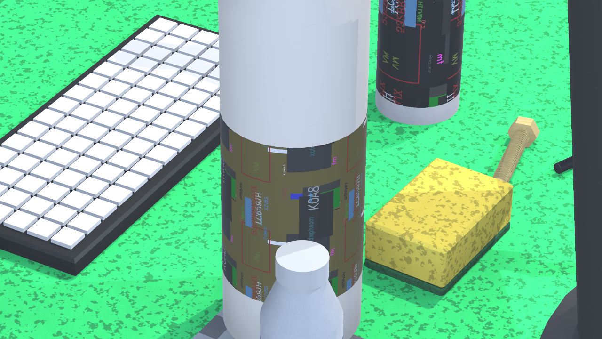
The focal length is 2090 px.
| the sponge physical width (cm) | 7 |
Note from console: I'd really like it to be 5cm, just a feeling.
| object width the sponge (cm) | 7 |
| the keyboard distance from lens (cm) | 146 |
